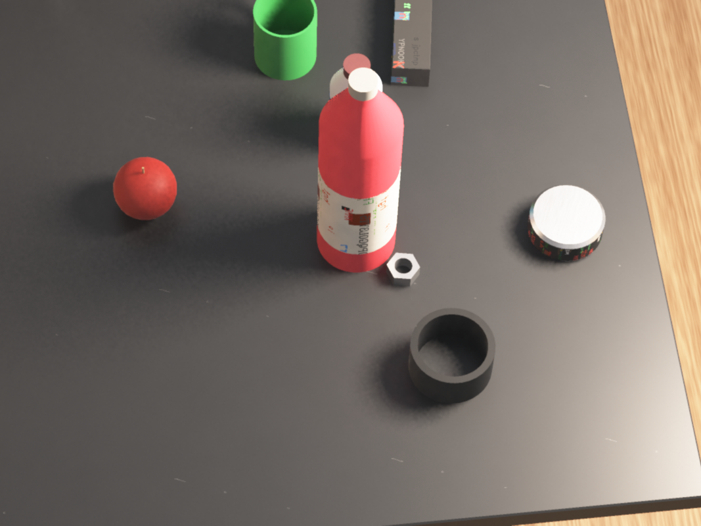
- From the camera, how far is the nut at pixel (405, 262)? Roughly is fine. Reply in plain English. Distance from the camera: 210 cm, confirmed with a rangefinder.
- The z-distance from the camera to the nut at pixel (405, 262) is 210 cm.
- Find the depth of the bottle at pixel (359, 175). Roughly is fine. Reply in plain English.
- The distance between the lens and the bottle at pixel (359, 175) is 196 cm.
